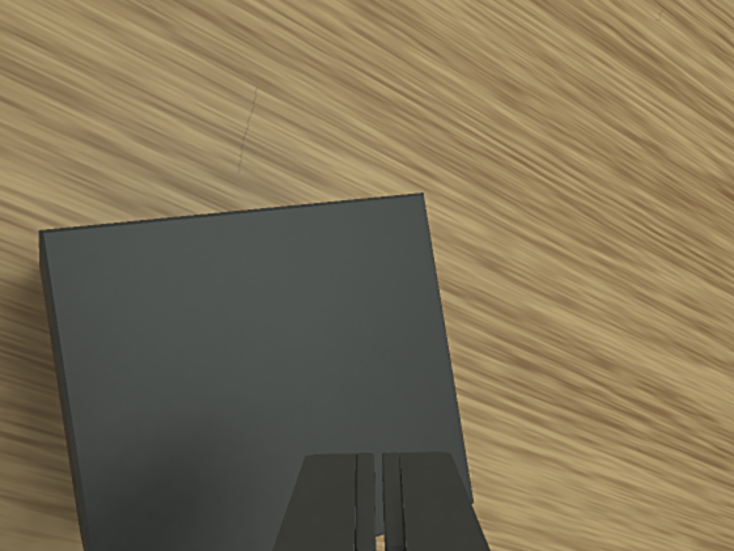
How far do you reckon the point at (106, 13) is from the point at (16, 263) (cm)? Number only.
8
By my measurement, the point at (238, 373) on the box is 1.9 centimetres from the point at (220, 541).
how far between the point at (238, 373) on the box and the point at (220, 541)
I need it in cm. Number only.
1.9
